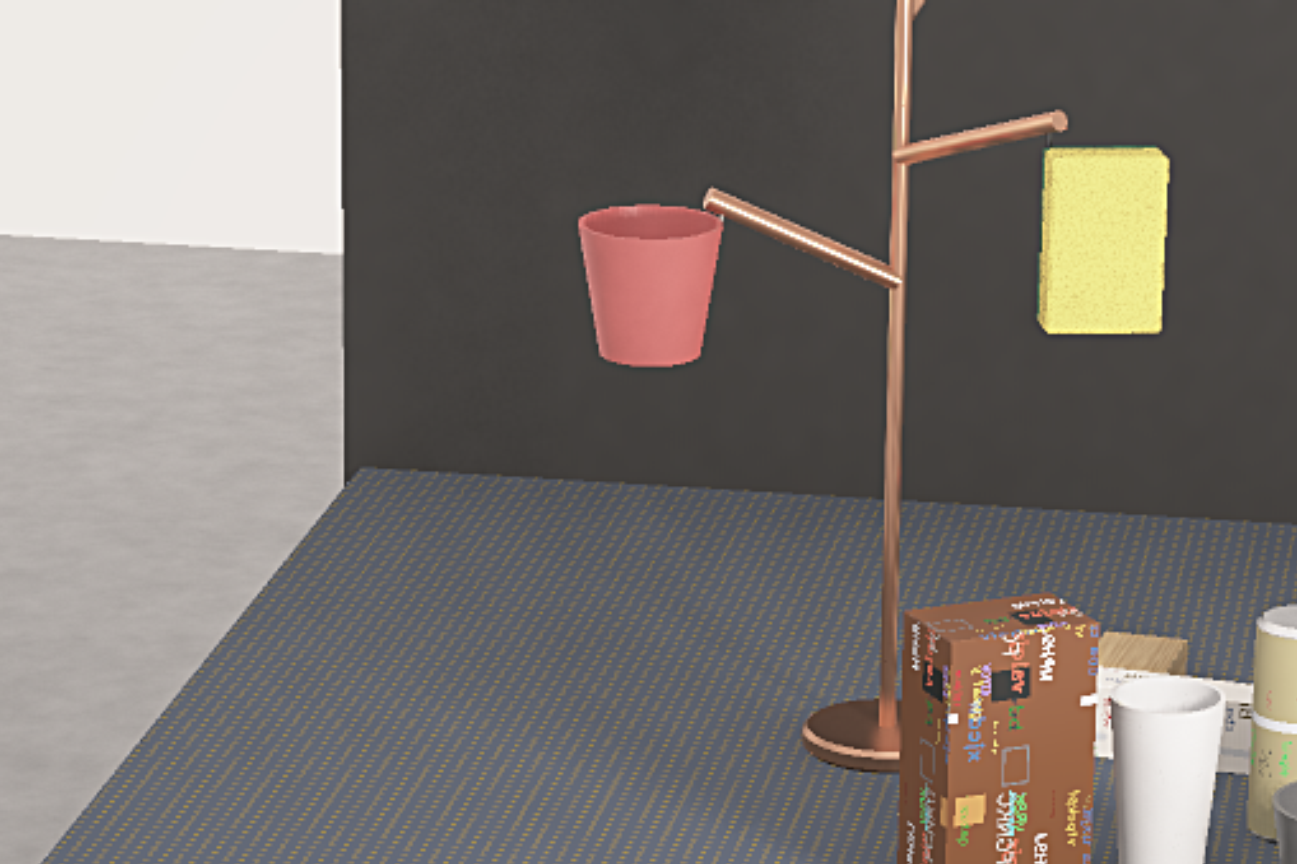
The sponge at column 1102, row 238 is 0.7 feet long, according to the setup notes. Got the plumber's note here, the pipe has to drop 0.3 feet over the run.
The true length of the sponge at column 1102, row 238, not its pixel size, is 0.7 feet.
